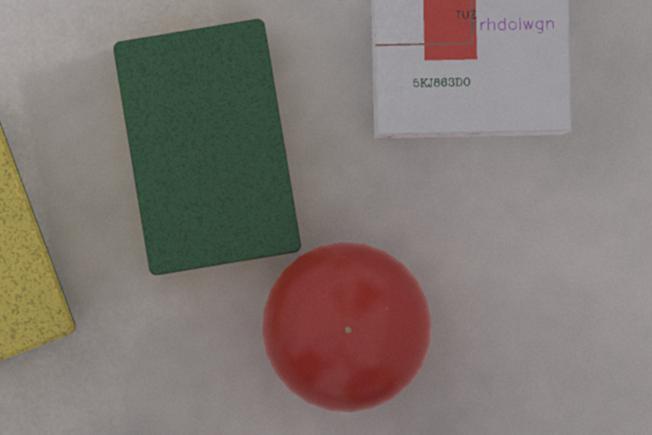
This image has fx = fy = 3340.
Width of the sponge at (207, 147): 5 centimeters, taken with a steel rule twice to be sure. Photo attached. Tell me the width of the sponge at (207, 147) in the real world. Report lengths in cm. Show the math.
Actual size ≈ 5.0 cm (your figure)
Answer: 5.0 cm
